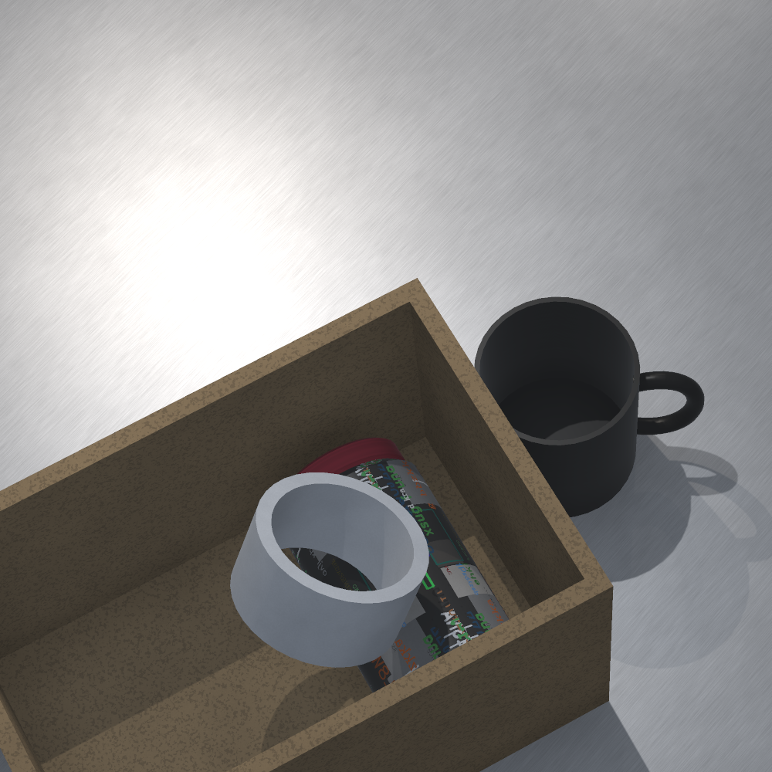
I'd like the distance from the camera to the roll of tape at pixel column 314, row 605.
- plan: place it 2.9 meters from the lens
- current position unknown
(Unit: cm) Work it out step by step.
Actual size ≈ 9.0 cm
Edges: (246, 537), (411, 603)
Size in pixels = √((411 - 246)² + (603 - 537)²) = 178 px
Focal length ≈ 2630 px
Depth = focal length × actual size / size in pixels = 2630 × 9.0 / 178 = 133.0 cm
